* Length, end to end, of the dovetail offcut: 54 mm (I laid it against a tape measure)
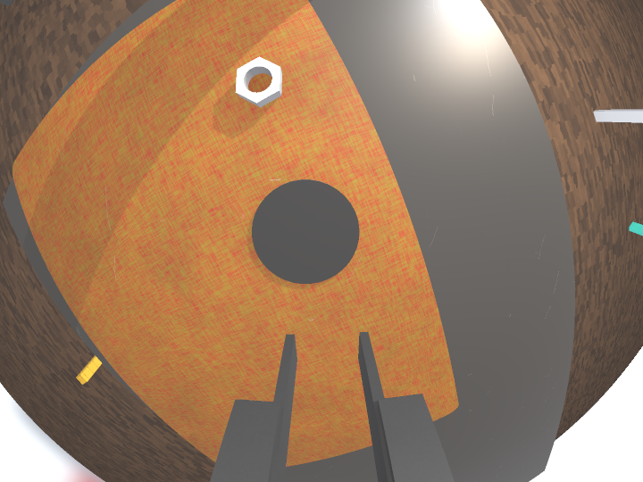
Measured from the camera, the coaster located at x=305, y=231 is 213 mm away.
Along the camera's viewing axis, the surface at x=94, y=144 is 180 mm out.
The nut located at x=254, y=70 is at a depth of 170 mm.
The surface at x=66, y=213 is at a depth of 195 mm.
